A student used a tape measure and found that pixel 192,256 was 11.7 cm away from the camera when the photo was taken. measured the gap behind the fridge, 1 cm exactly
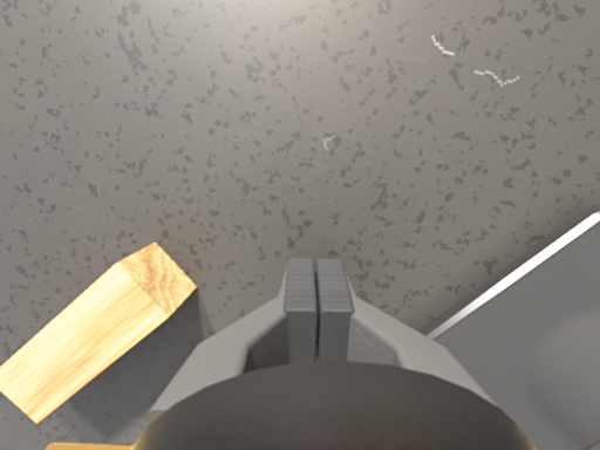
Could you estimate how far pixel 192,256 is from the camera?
11.7 cm

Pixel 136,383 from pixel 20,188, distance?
8.7 cm

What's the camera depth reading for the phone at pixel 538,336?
10.6 cm

